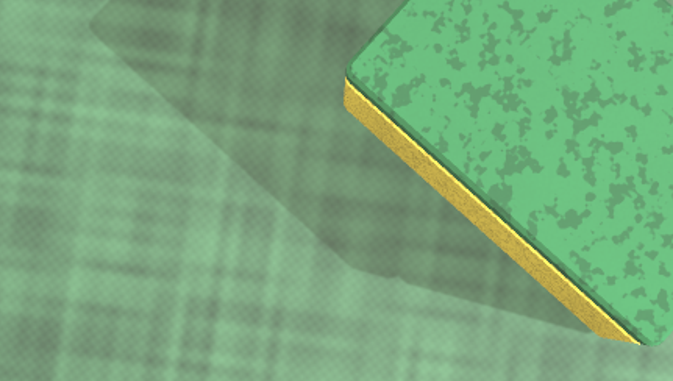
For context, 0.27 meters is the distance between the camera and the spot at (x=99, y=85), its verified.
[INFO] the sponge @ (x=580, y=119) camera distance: 0.227 meters
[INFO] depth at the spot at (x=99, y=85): 0.27 meters
